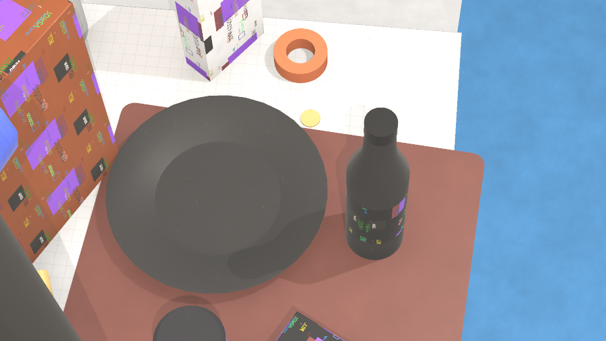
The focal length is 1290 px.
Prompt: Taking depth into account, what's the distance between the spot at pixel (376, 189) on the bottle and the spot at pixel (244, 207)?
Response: ~205 millimeters

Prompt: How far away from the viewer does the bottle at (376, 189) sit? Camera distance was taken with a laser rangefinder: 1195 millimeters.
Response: The depth is 1195 millimeters.

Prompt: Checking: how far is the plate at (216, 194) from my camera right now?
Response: The camera is 1361 millimeters from the plate at (216, 194).

